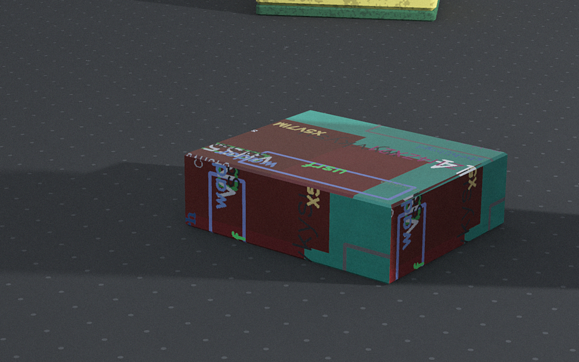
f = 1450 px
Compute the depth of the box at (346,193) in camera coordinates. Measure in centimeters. 44.9 centimetres
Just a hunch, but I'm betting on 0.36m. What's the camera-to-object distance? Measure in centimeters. 44.9 centimetres
